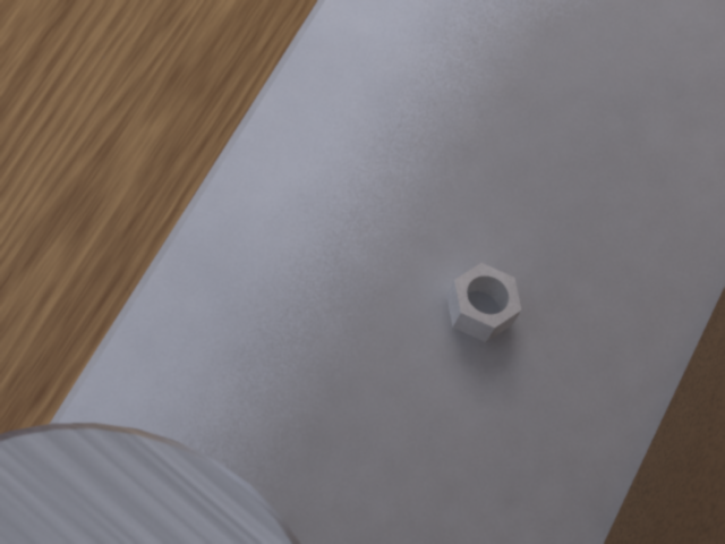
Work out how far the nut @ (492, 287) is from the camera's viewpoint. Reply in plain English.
The depth of the nut @ (492, 287) is 52 cm.

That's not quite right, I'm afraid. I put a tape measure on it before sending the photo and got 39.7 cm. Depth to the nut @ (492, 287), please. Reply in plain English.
The distance between the lens and the nut @ (492, 287) is 39.7 cm.

